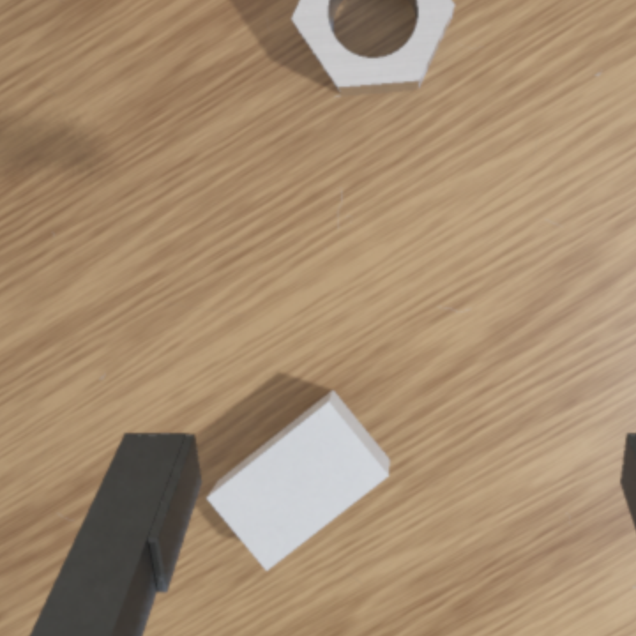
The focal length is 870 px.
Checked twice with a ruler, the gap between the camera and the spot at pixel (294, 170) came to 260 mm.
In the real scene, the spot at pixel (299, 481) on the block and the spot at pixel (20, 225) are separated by 115 mm, point to point.
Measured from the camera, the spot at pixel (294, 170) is 260 mm away.
